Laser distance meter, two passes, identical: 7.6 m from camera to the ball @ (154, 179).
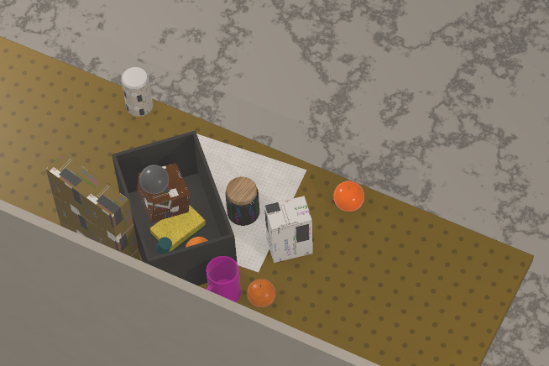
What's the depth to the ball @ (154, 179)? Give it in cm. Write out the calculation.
Distance from the camera = 760.0 cm (from the question)
So the depth is 760.0 cm.
